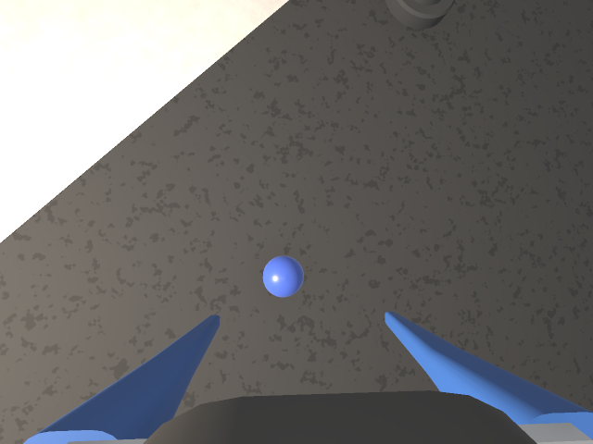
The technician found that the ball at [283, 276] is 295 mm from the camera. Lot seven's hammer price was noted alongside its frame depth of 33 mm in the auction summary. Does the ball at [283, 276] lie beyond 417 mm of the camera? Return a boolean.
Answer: False
